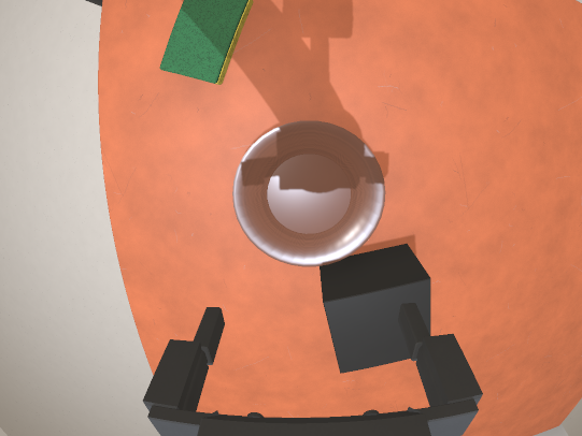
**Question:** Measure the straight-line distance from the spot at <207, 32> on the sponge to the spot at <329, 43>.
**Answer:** 11.1 cm

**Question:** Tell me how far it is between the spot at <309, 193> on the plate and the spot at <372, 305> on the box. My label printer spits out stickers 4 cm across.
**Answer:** 12.2 cm

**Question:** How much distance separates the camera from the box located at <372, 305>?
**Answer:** 26.5 cm

